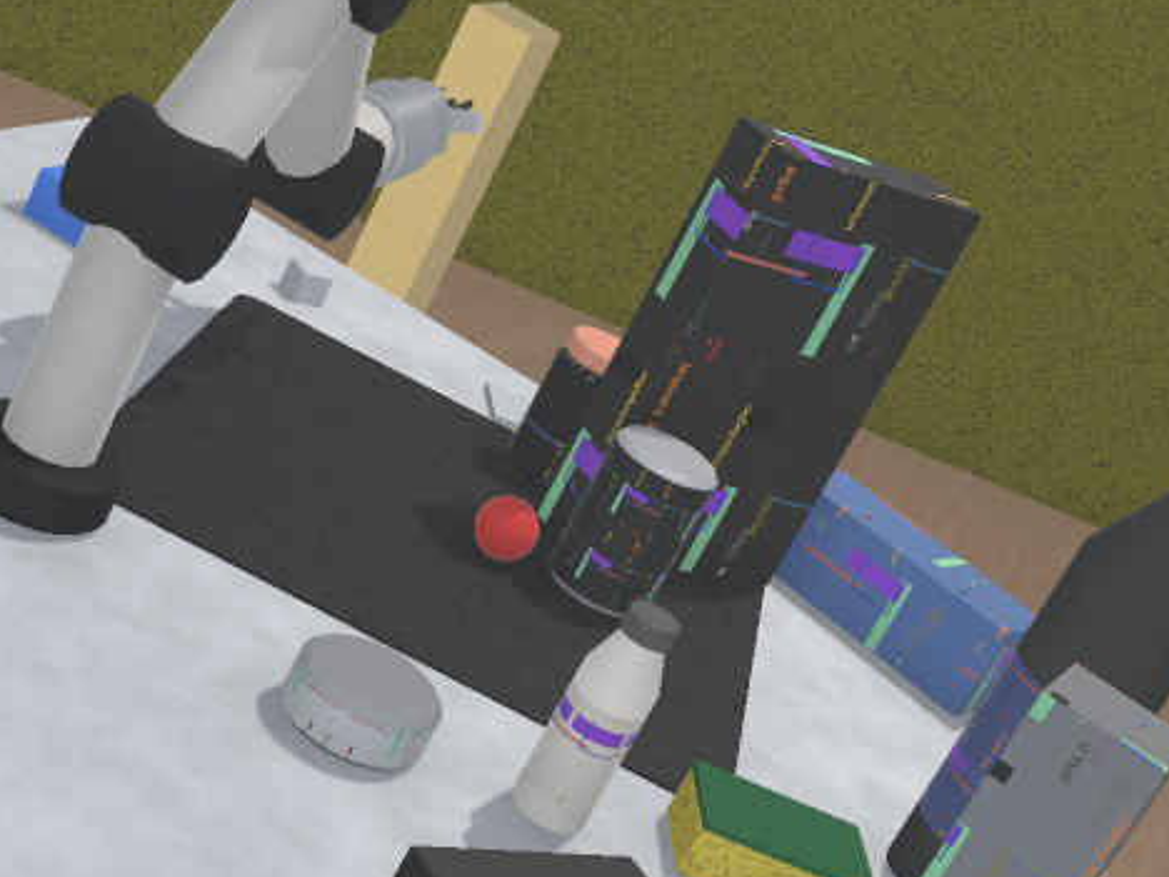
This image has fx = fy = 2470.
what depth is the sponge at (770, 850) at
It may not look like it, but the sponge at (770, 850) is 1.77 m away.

1.77 m

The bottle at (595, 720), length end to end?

around 0.18 m

